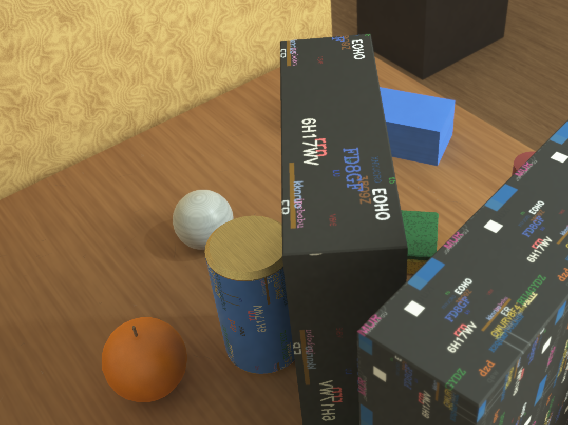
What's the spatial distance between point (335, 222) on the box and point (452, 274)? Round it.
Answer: 0.07 metres
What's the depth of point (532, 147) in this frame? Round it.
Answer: 2.24 metres
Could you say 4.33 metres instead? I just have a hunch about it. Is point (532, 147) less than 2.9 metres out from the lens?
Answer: yes
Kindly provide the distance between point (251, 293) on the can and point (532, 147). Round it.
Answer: 1.86 metres
